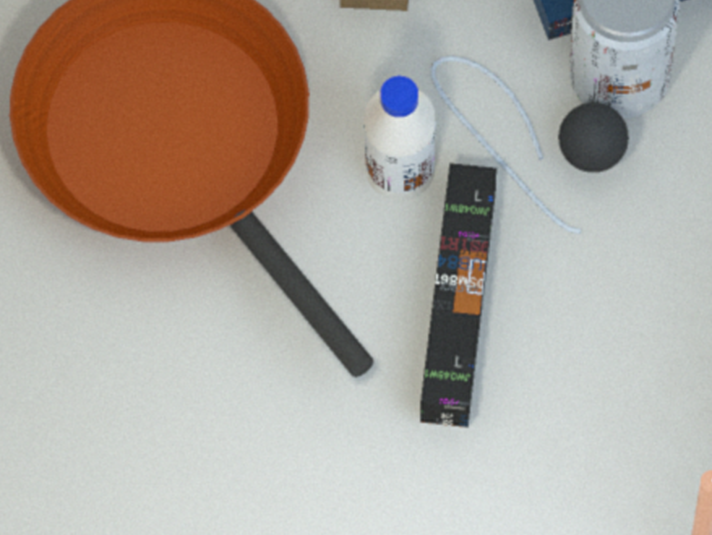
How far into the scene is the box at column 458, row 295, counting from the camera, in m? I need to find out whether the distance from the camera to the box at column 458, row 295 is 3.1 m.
About 3.5 m.

